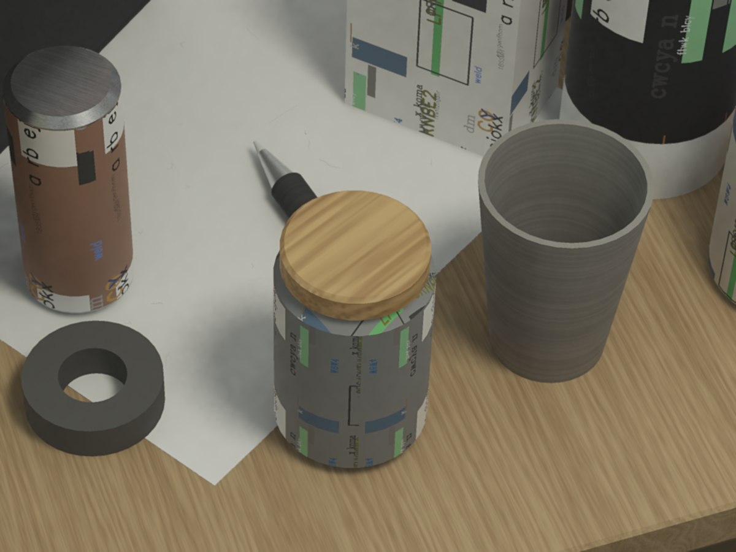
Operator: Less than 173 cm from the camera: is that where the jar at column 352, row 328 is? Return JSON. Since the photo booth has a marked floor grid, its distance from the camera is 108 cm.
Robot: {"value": true}
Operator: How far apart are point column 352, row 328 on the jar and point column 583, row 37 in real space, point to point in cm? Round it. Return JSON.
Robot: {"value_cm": 23}
